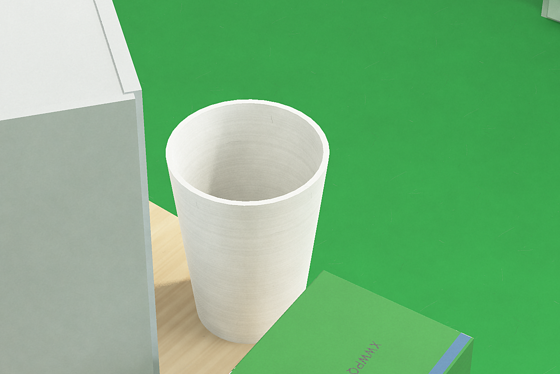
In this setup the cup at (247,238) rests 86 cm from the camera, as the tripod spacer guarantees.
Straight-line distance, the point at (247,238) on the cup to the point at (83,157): 28 cm.
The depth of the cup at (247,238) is 86 cm.
